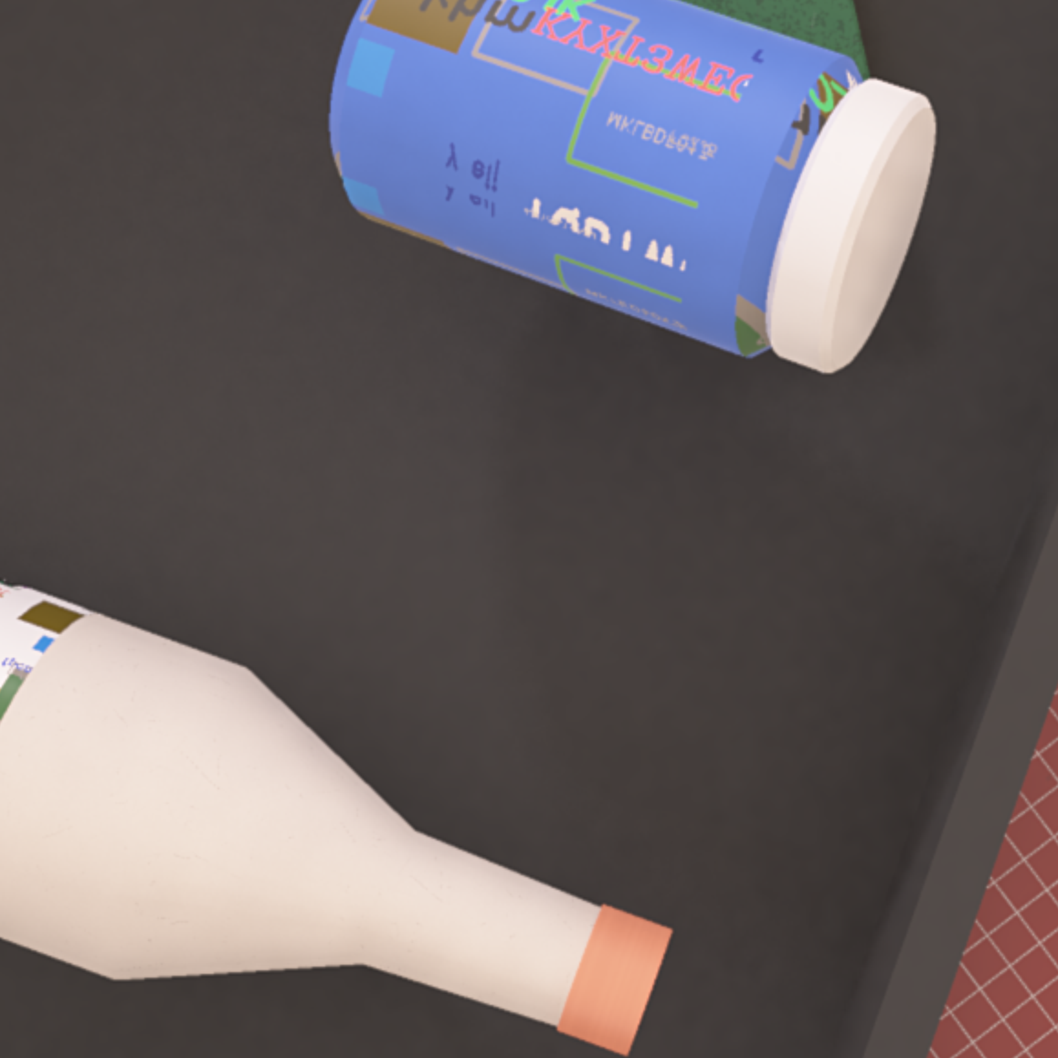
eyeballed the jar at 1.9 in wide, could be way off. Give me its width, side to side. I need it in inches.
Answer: roughly 2.5 in
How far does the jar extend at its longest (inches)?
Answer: roughly 5 in
